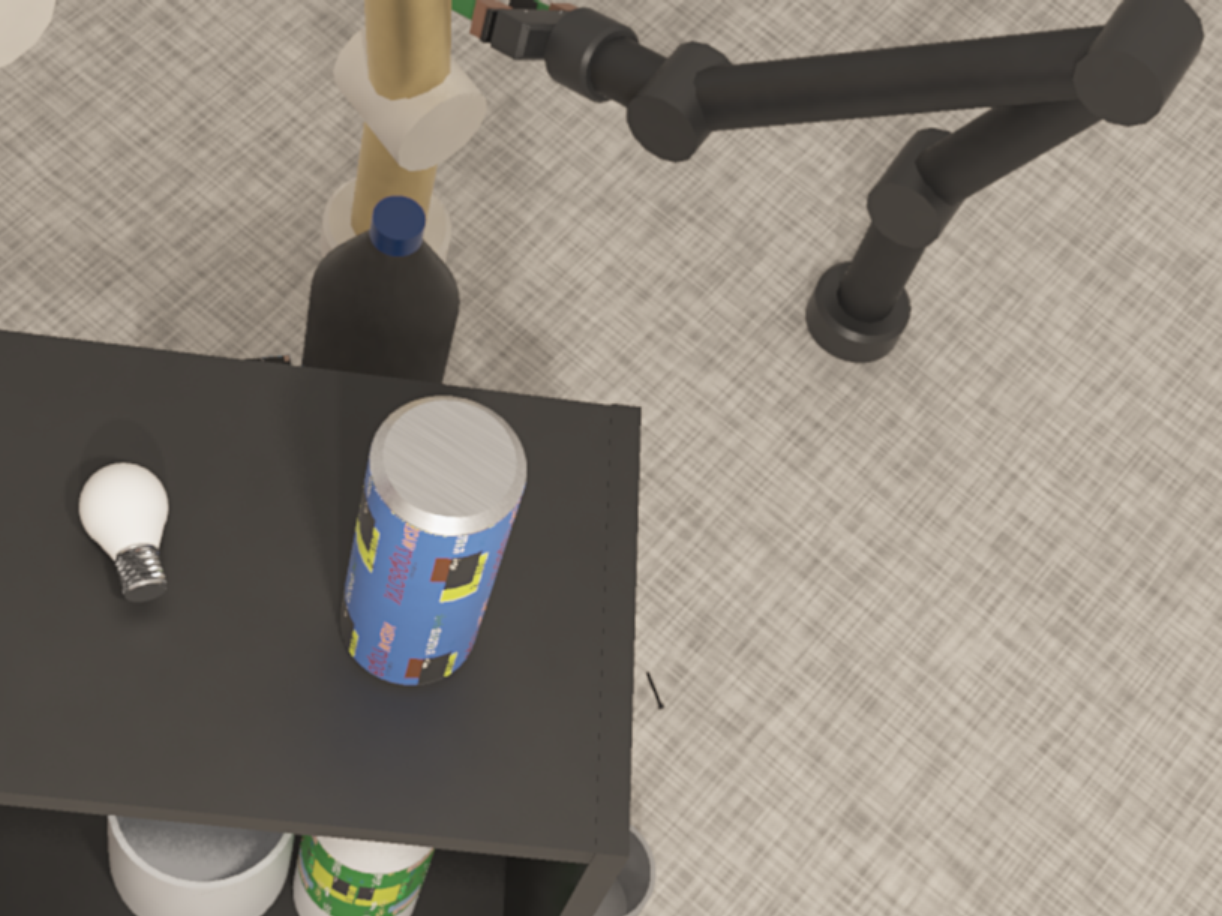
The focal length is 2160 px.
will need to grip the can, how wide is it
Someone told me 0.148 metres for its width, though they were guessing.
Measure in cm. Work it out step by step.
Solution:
Distance from the camera ~ 74.3 cm
Edge pixels: (357, 526), (501, 555)
Size in the image = sqrt((501 - 357)**2 + (555 - 526)**2) = 147 px
True size = distance from the camera * size in the image / focal length = 74.3 * 147 / 2160 = 5.1 cm
